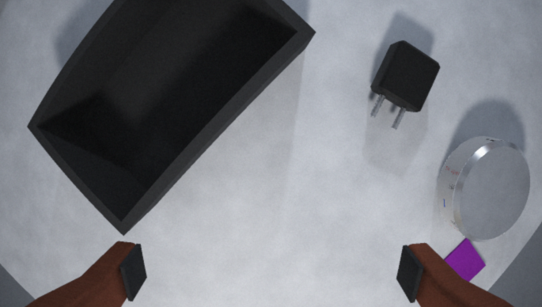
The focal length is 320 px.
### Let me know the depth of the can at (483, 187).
20.2 centimetres

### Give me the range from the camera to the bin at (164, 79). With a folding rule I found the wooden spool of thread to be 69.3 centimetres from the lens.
22.2 centimetres

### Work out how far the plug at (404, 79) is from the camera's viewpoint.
19.8 centimetres

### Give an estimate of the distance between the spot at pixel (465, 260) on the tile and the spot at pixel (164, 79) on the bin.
30.8 centimetres

